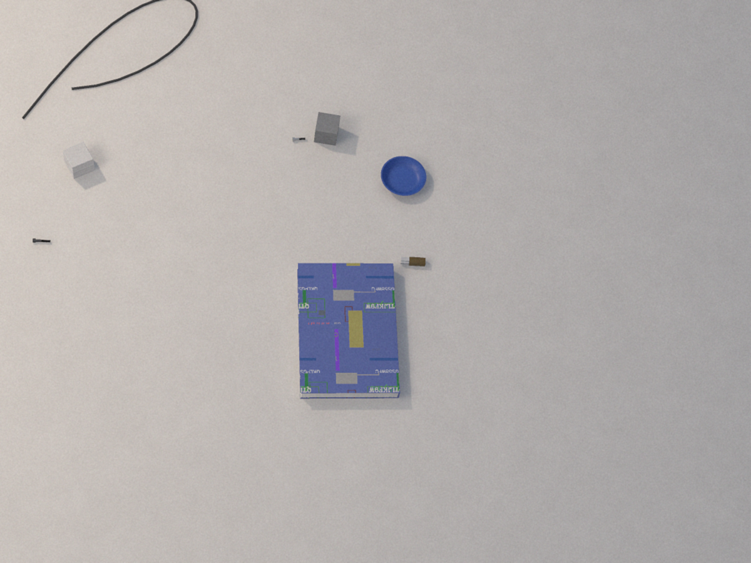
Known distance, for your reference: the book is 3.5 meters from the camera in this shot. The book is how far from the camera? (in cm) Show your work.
Distance from the camera ≈ 350.0 cm, as given
No estimate is needed, so the answer is 350.0 cm.
